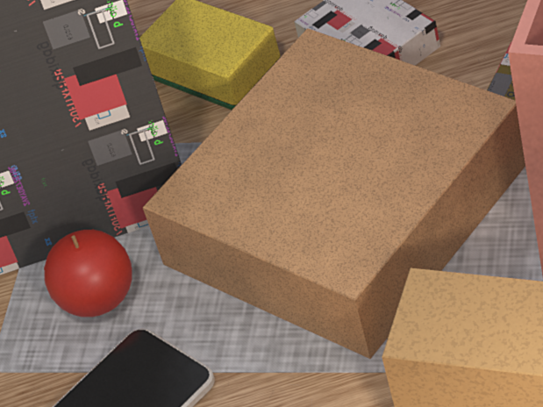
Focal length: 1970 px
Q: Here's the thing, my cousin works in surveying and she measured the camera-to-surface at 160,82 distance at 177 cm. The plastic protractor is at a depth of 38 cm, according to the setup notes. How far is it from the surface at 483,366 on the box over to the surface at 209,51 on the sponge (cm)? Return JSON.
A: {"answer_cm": 48.6}
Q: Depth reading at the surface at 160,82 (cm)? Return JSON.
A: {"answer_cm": 177}
